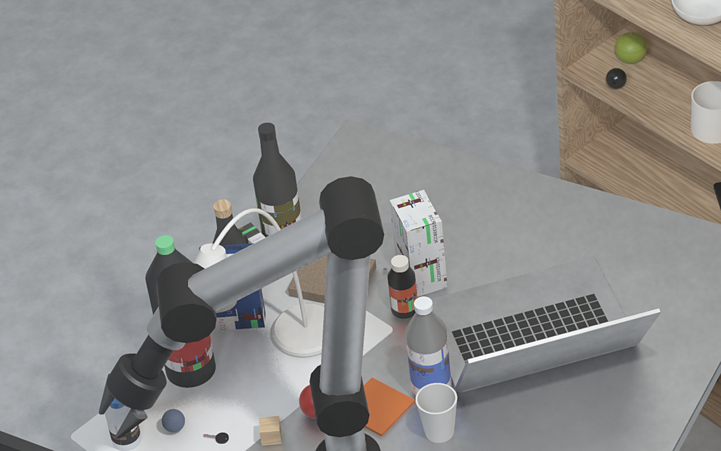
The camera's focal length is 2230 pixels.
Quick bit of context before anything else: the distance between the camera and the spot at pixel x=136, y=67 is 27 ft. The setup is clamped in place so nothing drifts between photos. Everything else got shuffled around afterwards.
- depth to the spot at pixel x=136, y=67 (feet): 27
